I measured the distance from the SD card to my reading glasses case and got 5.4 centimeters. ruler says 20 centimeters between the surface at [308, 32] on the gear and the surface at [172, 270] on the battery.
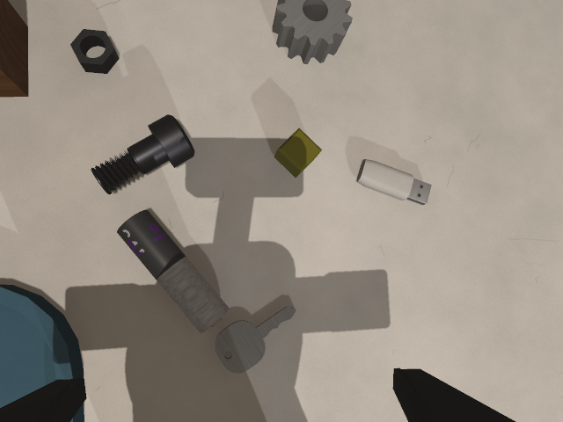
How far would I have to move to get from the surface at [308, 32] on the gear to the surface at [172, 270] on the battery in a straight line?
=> The answer is 20 centimeters.
